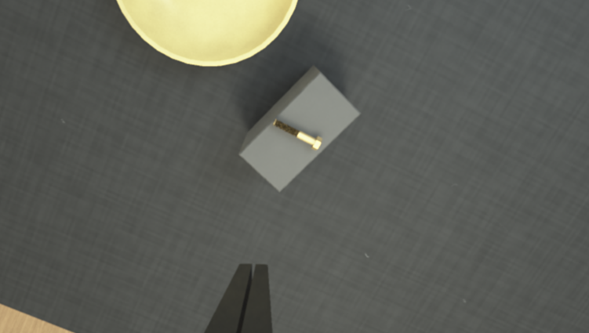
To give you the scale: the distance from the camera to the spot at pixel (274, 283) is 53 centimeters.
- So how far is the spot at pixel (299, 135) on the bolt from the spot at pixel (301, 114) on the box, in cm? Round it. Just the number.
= 2
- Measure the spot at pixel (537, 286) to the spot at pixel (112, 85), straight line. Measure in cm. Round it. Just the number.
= 52
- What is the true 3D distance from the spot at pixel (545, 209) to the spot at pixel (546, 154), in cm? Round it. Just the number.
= 6
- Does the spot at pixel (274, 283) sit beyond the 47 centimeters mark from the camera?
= yes
